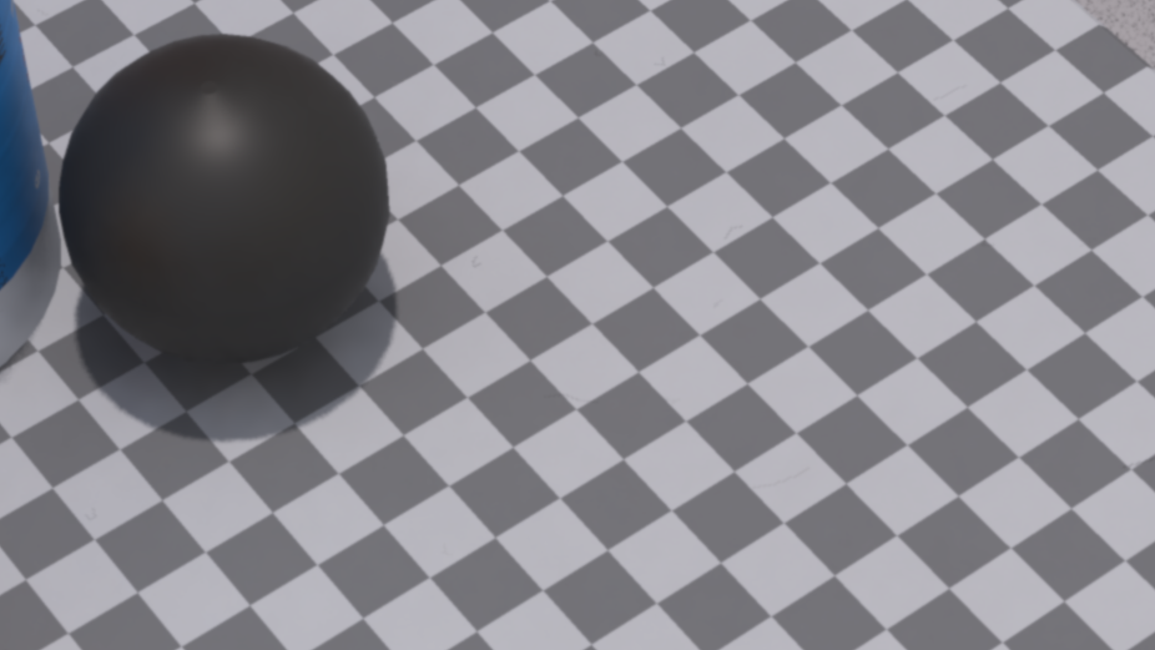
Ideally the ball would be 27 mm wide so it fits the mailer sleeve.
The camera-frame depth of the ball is 490 mm.
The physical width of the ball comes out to 46 mm.
